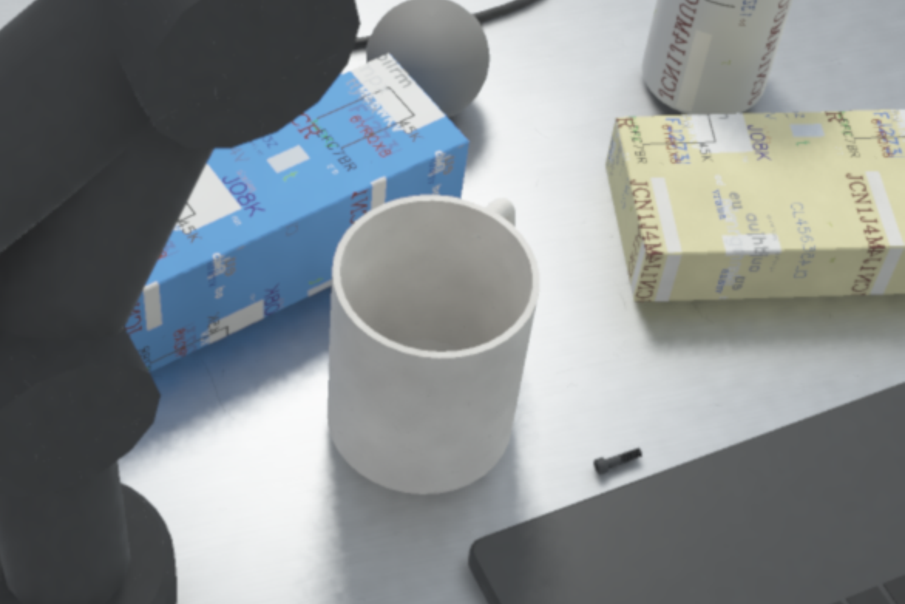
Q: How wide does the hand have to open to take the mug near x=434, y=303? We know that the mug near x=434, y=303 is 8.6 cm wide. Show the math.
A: True span = 8.6 cm (from the question)
So the width is 8.6 cm.
